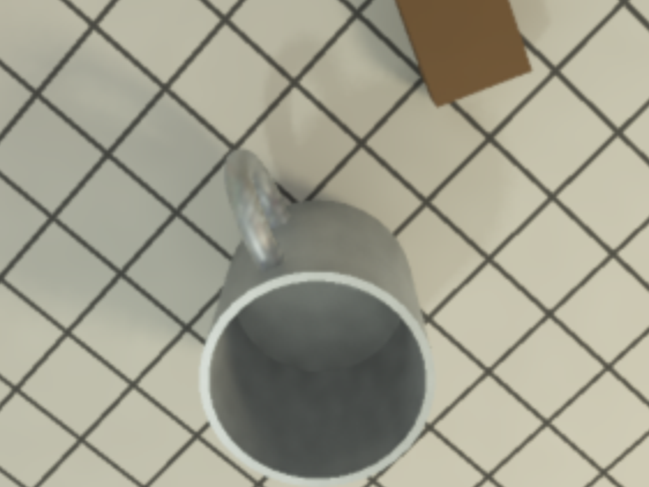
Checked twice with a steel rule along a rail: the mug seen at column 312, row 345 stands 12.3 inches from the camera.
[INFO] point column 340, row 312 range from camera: 12.2 inches.
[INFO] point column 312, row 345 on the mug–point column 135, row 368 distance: 2.4 inches.
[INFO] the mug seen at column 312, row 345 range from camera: 12.3 inches.
